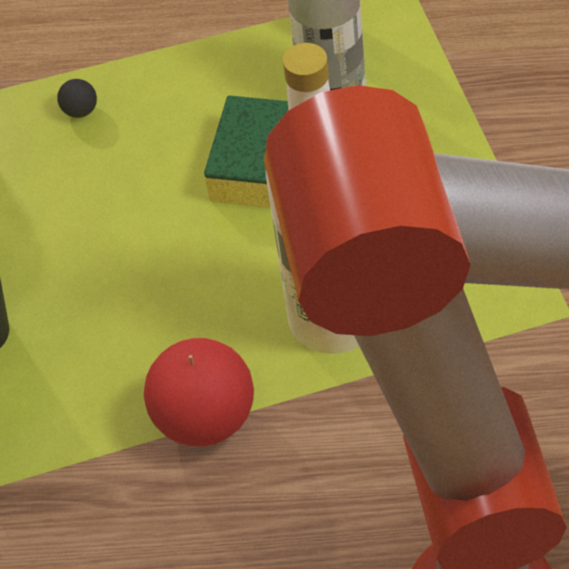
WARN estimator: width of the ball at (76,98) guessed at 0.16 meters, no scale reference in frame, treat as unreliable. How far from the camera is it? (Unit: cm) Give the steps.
Physical size ≈ 3.4 cm
Endpoints: (57, 98), (96, 98)
Size in the image = 96 - 57 = 39 px
Focal length ≈ 1670 px
Depth = focal length · physical size / size in the image = 1670 · 3.4 / 39 = 145.6 cm
